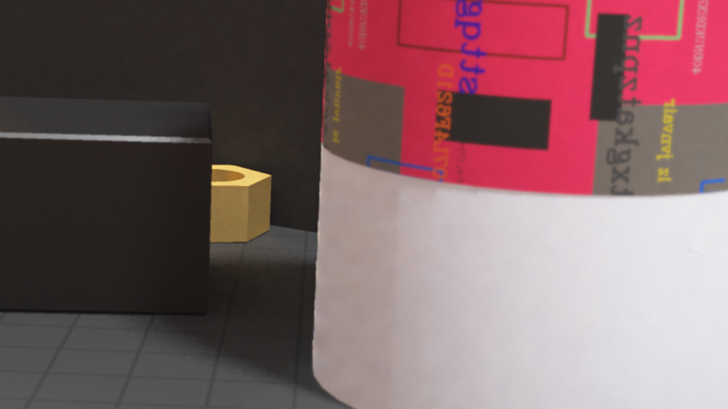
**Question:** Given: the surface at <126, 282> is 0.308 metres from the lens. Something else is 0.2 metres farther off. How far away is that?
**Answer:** 0.508 metres

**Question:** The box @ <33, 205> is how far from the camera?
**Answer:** 0.303 metres

